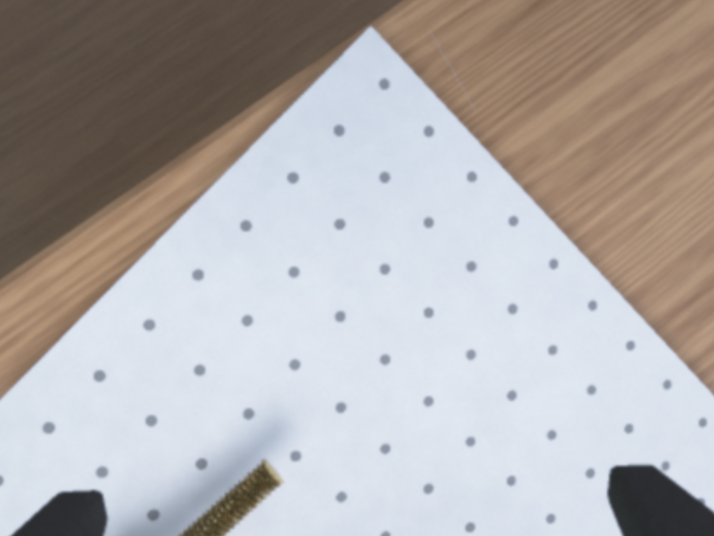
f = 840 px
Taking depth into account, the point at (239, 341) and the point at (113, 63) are 825 mm apart.
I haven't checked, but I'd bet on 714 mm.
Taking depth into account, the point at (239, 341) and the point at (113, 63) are 825 mm apart.
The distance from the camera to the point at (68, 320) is 202 mm.
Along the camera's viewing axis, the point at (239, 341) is 209 mm out.
